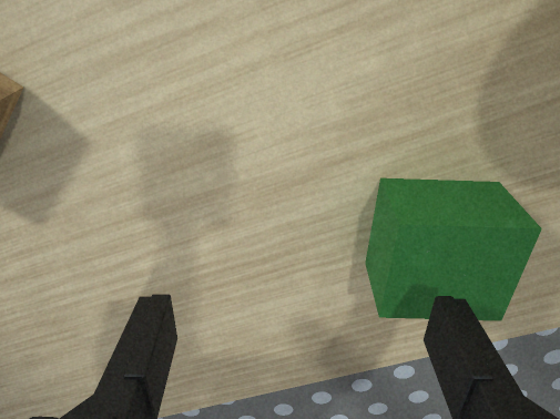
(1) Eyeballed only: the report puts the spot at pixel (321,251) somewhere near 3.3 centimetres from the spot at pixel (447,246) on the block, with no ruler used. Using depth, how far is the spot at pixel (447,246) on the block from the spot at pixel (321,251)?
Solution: about 6.1 centimetres
